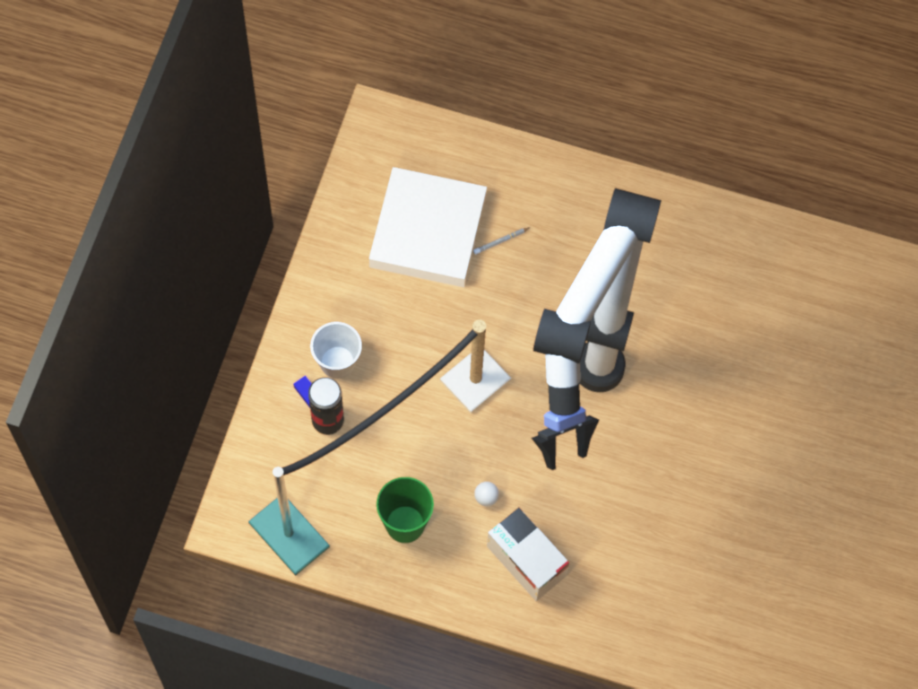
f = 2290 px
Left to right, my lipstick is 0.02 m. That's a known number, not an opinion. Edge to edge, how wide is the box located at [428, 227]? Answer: Looks like 0.16 m.
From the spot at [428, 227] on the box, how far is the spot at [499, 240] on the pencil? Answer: My estimate is 0.12 m.
